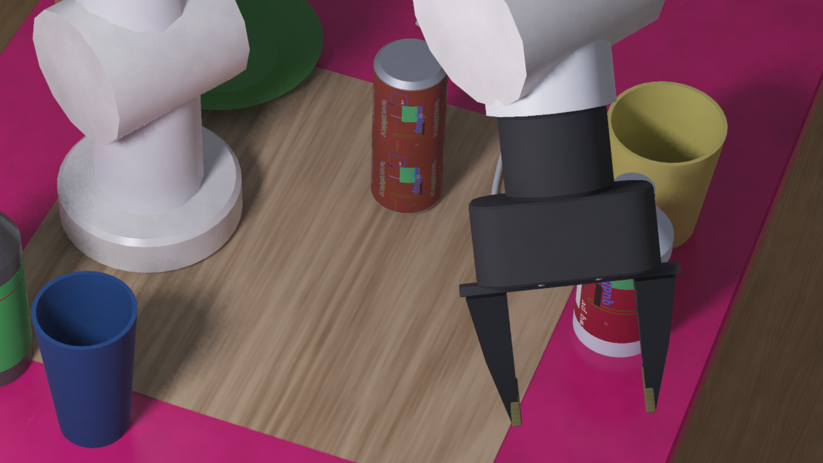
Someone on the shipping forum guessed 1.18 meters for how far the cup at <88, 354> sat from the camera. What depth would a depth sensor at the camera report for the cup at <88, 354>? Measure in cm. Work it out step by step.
Physical size ~ 6.0 cm
Edges: (42, 359), (134, 359)
Size in the image = 134 - 42 = 92 px
Focal length ~ 2700 px
Distance from the camera = focal length * physical size / size in the image = 2700 * 6.0 / 92 = 176.1 cm
